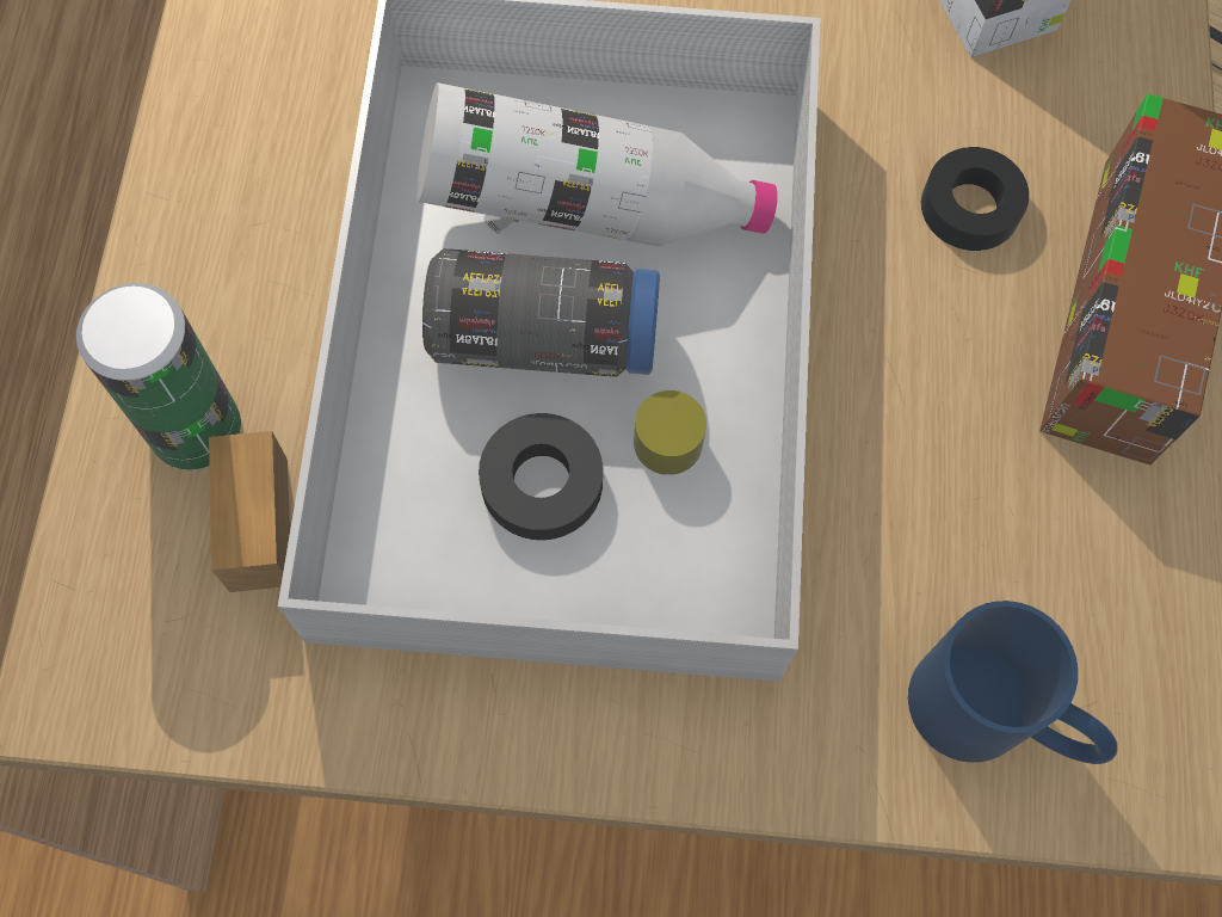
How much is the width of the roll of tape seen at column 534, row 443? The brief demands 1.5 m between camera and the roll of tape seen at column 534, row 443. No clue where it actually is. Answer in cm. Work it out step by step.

Distance ≈ 81.4 cm
Opposite edges: (479, 477), (602, 477)
Size in pixels = 602 - 479 = 123 px
Focal length ≈ 1470 px
Real size = distance * size in pixels / focal length = 81.4 * 123 / 1470 = 6.8 cm
